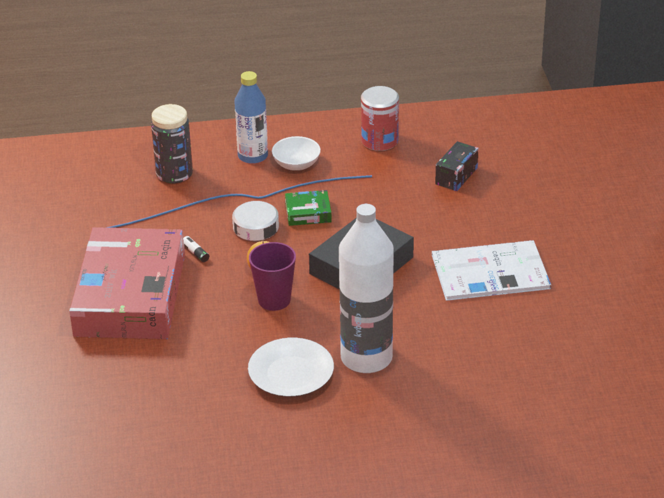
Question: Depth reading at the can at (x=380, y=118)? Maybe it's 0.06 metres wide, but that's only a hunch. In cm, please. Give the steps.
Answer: Real span ≈ 7.3 cm
Opposite edges: (361, 118), (398, 118)
Apparent span = 398 - 361 = 37 px
Focal length ≈ 1700 px
Depth = focal length × real span / apparent span = 1700 × 7.3 / 37 = 335.4 cm
